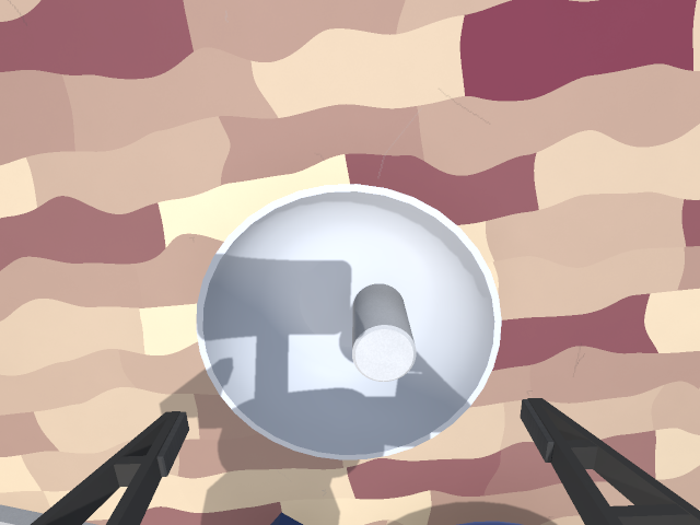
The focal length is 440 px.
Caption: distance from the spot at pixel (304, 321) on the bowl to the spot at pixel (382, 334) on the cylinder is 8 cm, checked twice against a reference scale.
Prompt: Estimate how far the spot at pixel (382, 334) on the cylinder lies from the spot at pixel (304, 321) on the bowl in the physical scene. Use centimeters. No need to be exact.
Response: 8

